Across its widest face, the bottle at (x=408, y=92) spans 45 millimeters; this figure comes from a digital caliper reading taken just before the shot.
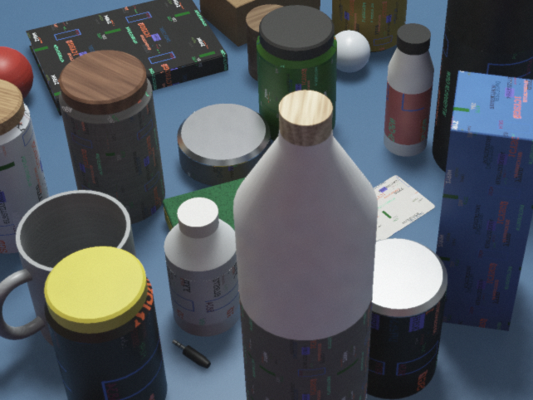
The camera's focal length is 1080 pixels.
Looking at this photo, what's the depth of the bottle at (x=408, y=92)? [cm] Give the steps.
Physical span = 4.5 cm (given)
Edge pixels: (387, 88), (432, 91)
Span in pixels = √((432 - 387)² + (91 - 88)²) = 45 px
Depth = focal length × physical span / span in pixels = 1080 × 4.5 / 45 = 108.0 cm
